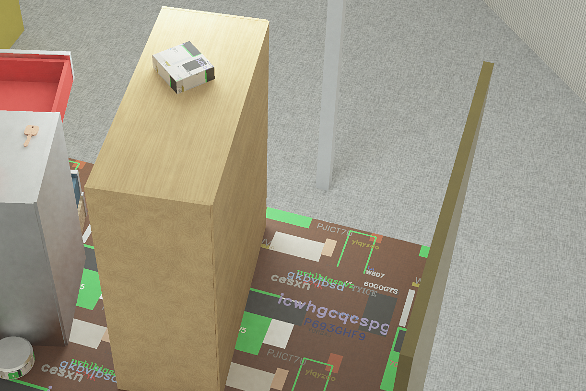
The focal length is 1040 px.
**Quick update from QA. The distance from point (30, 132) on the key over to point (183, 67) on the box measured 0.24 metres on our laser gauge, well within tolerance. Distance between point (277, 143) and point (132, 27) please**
0.6 metres

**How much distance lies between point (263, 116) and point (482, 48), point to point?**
1.51 metres

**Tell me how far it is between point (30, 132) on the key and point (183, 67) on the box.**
0.24 metres

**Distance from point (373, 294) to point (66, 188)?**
0.49 metres

